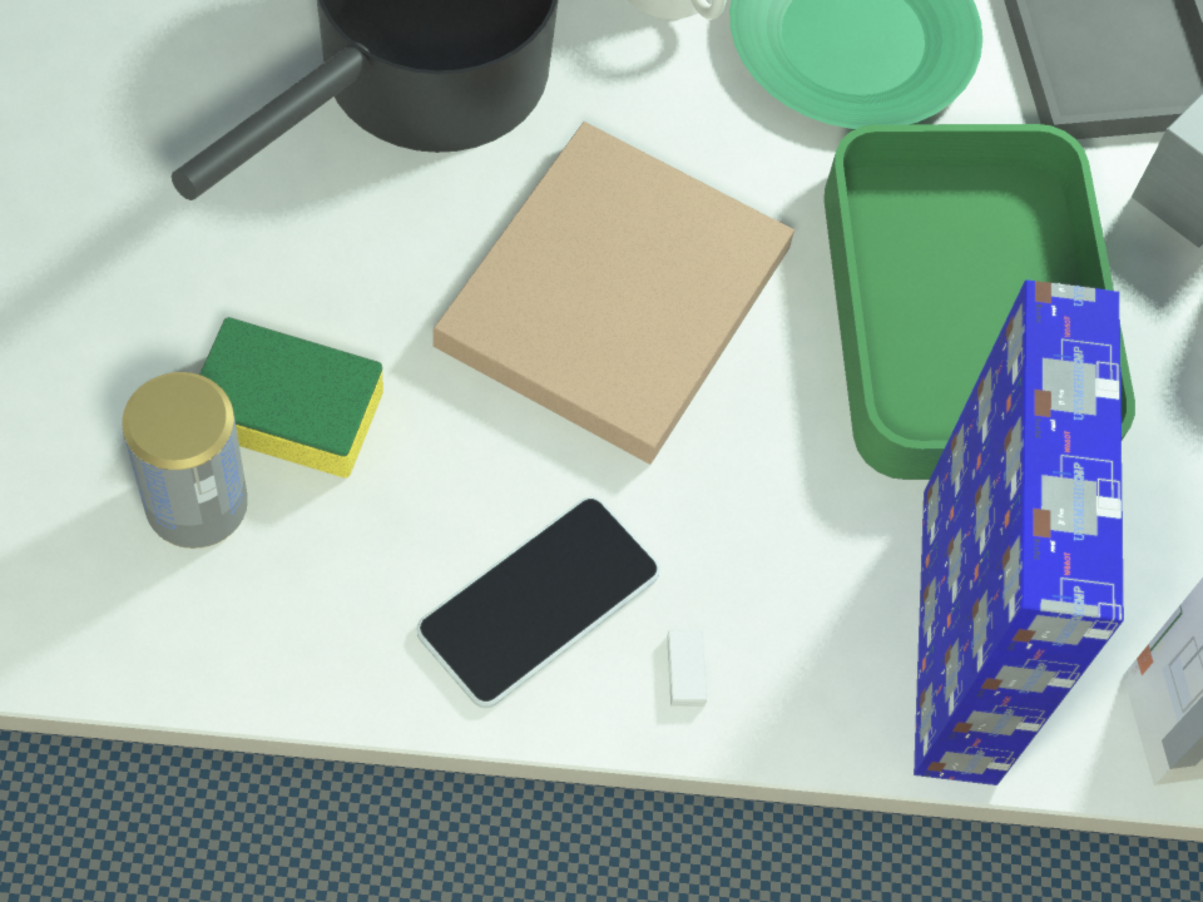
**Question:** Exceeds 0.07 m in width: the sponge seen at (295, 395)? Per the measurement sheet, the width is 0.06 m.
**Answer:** Nope.

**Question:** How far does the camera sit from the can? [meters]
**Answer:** The camera is 0.95 m from the can.

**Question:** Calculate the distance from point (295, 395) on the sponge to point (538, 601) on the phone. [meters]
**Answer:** 0.16 m

